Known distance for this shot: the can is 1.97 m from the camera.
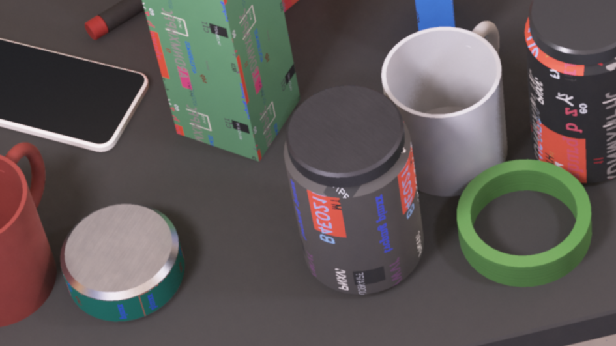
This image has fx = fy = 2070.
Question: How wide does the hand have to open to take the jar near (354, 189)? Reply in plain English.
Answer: Edge to edge, the jar near (354, 189) spans 0.11 m.

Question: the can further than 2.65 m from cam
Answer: no

